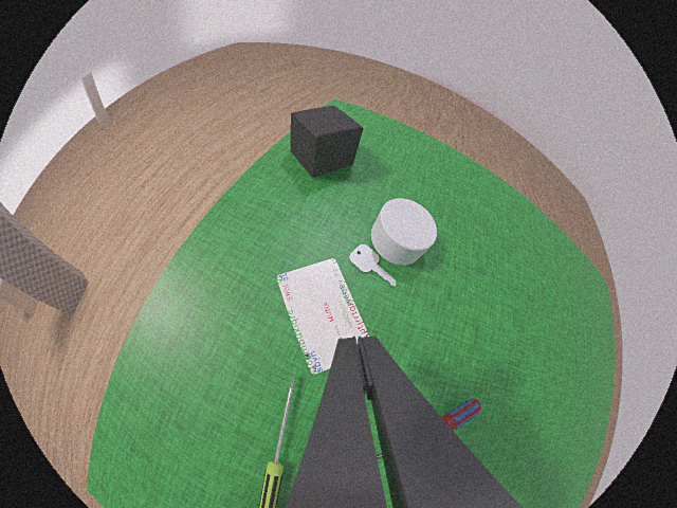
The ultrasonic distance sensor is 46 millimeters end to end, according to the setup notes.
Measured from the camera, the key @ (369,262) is 199 millimeters away.
